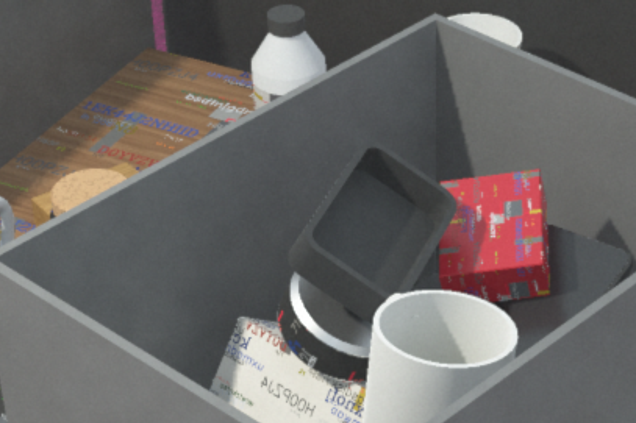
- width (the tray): 0.07 metres
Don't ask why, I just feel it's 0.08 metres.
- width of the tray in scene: 0.07 metres
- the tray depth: 1.22 metres
